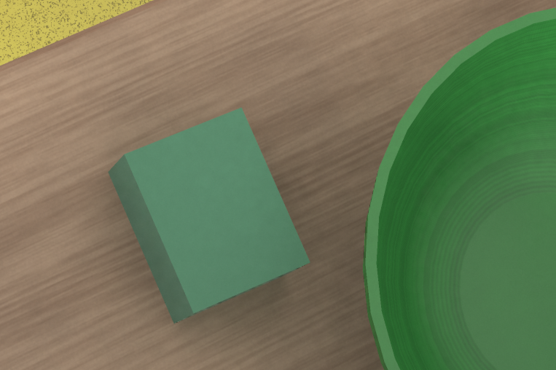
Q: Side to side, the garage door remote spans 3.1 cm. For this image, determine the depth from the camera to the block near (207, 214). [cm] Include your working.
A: Physical size ≈ 4.1 cm
Edge pixels: (139, 243), (275, 183)
Size in the image = √((275 − 139)² + (243 − 183)²) = 149 px
Focal length ≈ 1800 px
Depth = focal length × physical size / size in the image = 1800 × 4.1 / 149 = 49.5 cm
